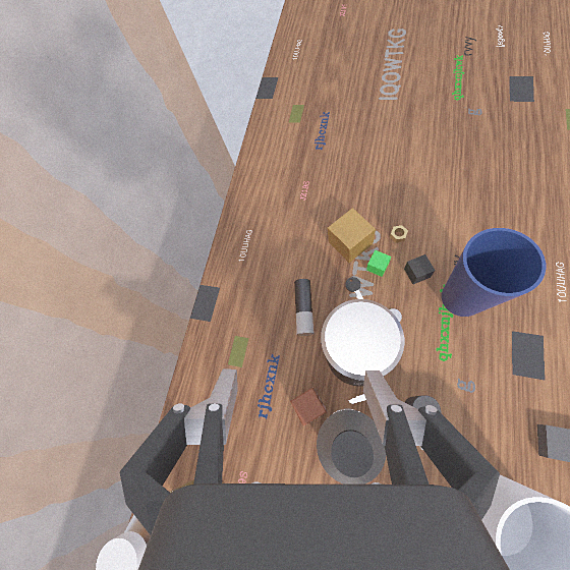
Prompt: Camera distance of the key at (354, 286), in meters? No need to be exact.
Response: 0.42 meters.

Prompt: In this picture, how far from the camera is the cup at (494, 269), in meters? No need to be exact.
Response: 0.35 meters.

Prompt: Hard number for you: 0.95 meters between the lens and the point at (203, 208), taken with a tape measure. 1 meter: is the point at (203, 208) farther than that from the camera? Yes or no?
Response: No.

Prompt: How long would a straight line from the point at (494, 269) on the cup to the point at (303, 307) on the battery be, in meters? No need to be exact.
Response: 0.2 meters.

